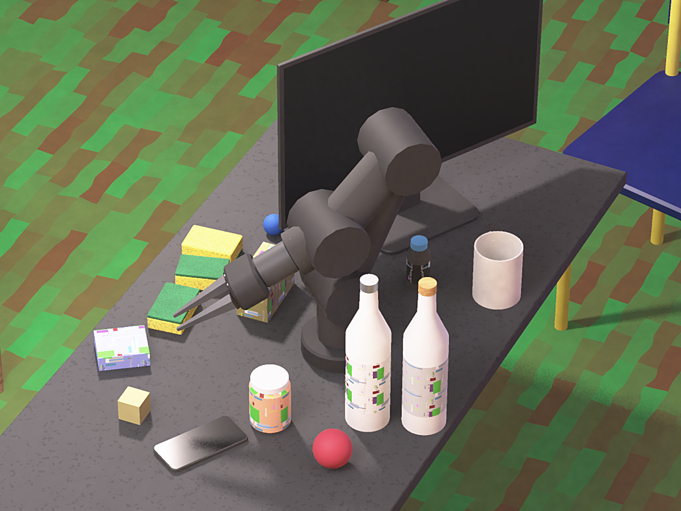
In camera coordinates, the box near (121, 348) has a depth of 5.2 m.
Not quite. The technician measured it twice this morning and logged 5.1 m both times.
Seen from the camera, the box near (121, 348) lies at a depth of 5.1 m.
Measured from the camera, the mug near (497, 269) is 5.2 m away.
